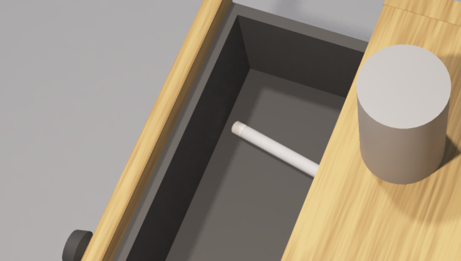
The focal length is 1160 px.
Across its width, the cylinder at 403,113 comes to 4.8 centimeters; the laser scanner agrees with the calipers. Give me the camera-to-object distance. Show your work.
Physical size ≈ 4.8 cm (given)
Edge pixels: (357, 114), (448, 114)
Size in the image = 448 - 357 = 91 px
Depth = focal length × physical size / size in the image = 1160 × 4.8 / 91 = 61.2 cm
